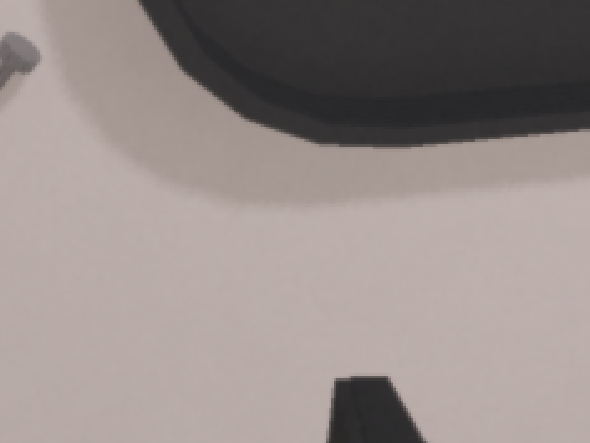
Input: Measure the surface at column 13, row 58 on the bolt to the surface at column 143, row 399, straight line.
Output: about 10.8 centimeters
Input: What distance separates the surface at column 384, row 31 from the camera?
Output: about 15.3 centimeters
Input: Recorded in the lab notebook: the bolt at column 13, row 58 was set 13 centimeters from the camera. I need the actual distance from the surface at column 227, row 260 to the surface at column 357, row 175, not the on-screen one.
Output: about 3.3 centimeters
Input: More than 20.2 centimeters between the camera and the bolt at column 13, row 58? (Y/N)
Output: N
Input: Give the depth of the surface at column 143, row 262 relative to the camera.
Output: about 17.7 centimeters
